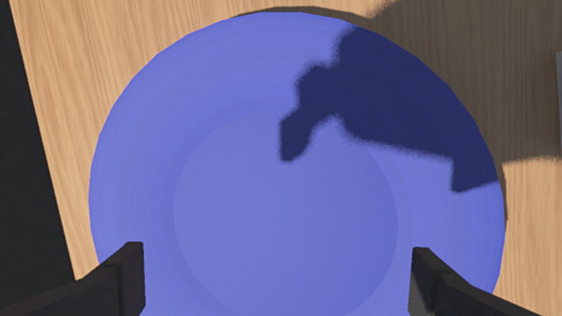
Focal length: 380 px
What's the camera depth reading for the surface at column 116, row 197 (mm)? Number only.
251
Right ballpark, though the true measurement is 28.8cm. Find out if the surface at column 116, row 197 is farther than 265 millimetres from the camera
yes
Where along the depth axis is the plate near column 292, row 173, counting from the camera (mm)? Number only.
269
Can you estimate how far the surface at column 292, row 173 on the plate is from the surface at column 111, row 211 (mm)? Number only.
144
